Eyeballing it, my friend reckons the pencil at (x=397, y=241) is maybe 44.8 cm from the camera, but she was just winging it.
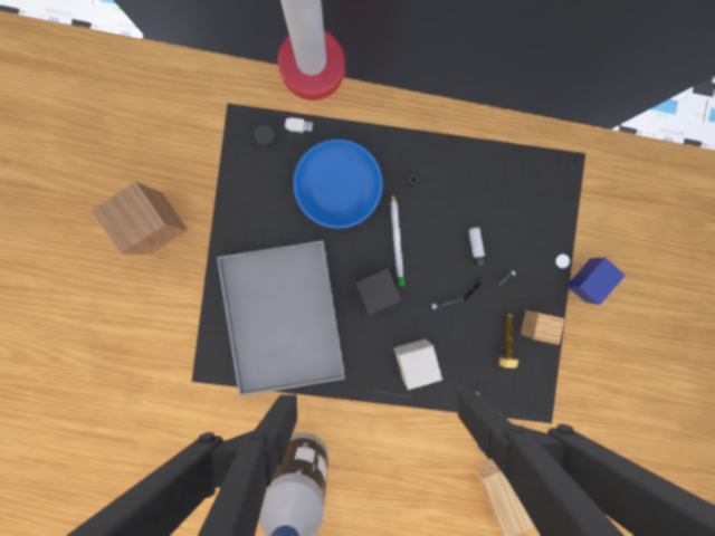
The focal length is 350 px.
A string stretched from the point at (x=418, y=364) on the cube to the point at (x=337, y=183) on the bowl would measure 26.6 cm.
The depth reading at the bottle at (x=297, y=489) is 37.5 cm.
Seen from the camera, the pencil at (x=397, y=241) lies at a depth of 48.9 cm.
